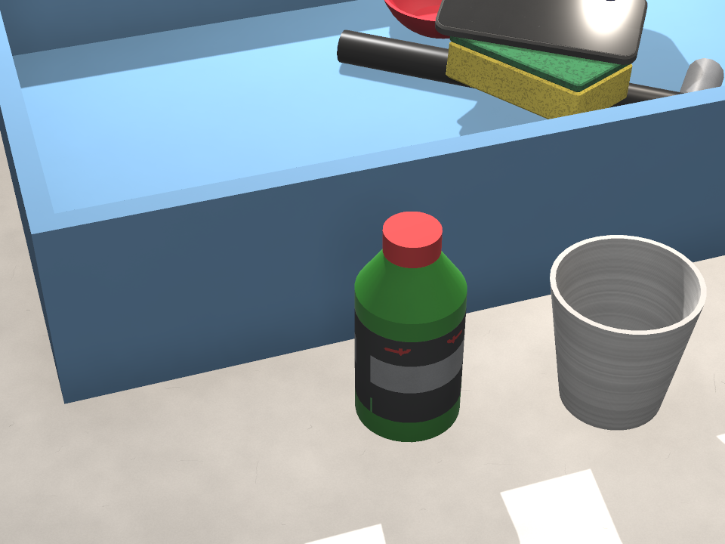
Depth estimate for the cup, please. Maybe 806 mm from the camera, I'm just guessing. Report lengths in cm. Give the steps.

Actual size ≈ 10.5 cm
Edge pixels: (572, 415), (648, 238)
Apparent size = √((648 − 572)² + (415 − 238)²) = 193 px
Focal length ≈ 1370 px
Distance from the camera = focal length × actual size / apparent size = 1370 × 10.5 / 193 = 74.5 cm
